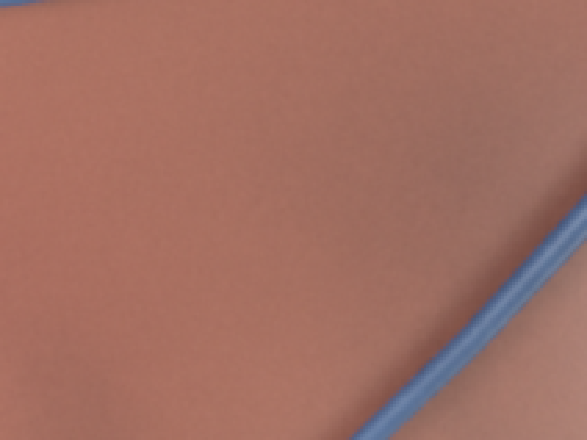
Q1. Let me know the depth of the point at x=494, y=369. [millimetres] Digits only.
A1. 264

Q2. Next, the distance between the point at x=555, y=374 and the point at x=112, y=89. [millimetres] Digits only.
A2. 115

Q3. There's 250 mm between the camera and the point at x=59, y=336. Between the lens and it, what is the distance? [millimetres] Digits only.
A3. 250

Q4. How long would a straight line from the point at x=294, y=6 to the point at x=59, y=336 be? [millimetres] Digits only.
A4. 89

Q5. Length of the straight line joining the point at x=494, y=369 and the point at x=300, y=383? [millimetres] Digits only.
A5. 41

